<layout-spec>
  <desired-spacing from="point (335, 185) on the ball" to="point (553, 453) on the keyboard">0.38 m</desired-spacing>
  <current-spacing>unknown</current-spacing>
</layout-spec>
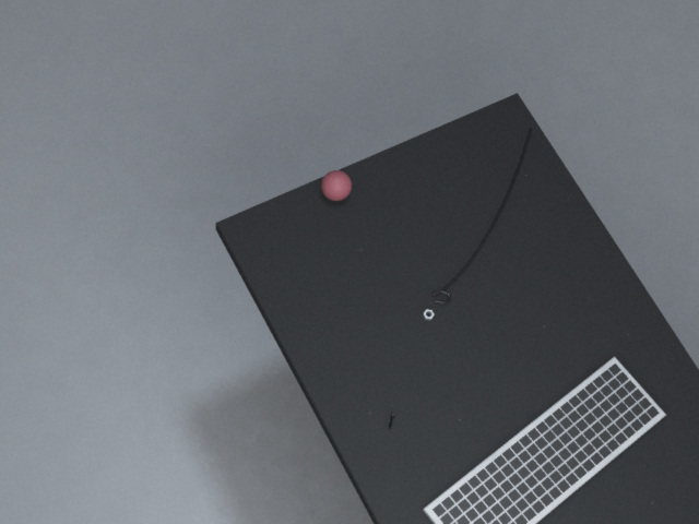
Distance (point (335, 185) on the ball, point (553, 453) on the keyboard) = 0.59 m
